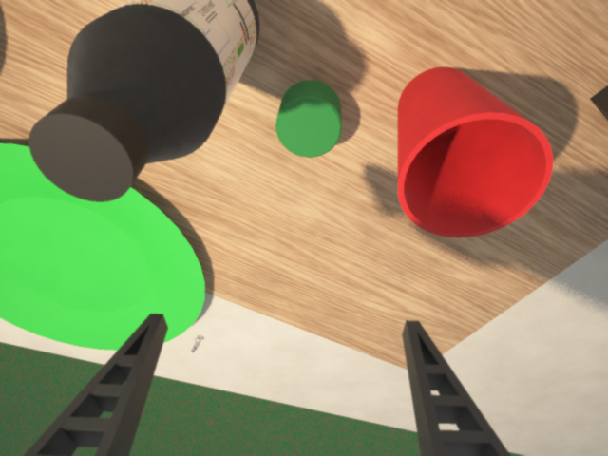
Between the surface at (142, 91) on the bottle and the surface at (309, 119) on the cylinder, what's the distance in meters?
0.137
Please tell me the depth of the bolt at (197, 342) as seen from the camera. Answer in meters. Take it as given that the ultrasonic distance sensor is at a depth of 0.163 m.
0.462
